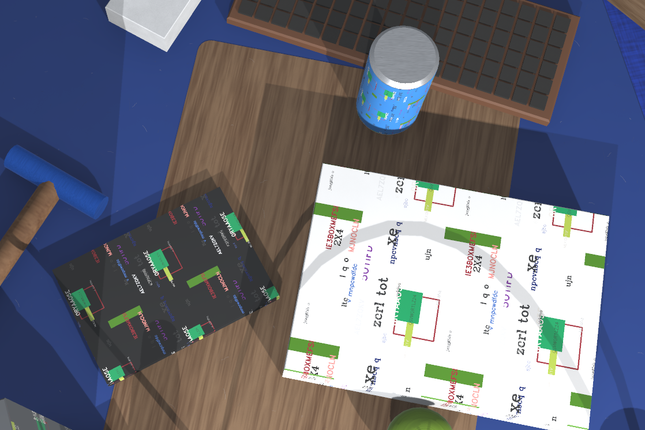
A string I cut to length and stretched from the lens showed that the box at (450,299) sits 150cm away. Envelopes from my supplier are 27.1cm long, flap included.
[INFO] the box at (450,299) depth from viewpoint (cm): 150
